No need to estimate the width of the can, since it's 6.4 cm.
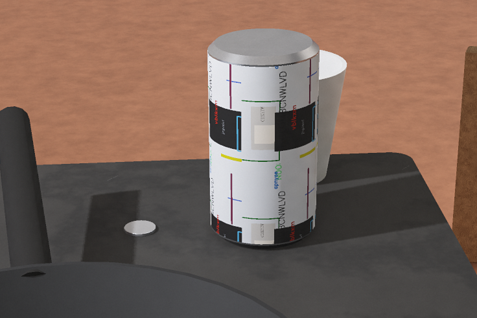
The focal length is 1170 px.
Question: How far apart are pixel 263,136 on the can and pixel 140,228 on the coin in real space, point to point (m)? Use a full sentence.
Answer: Measured point to point, pixel 263,136 on the can and pixel 140,228 on the coin are 0.11m apart.

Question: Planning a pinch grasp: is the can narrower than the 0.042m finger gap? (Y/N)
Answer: N

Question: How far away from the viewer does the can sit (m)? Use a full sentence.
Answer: Measured from the camera, the can is 0.679m away.

